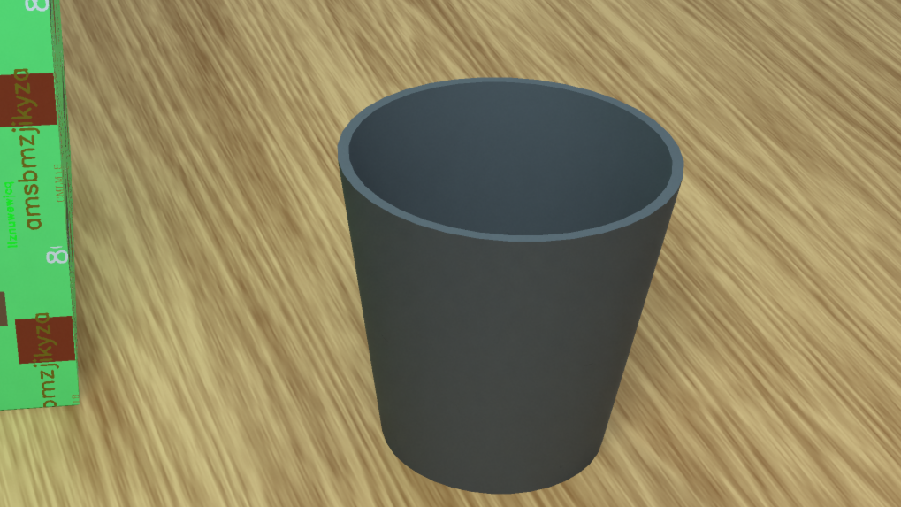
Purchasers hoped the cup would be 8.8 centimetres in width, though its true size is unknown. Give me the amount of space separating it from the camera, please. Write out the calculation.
True size ≈ 8.0 cm
Edges: (350, 236), (638, 324)
Size in the image = sqrt((638 - 350)^2 + (324 - 236)^2) = 301 px
Focal length ≈ 1920 px
Distance from the camera = focal length * true size / size in the image = 1920 * 8.0 / 301 = 51.0 cm
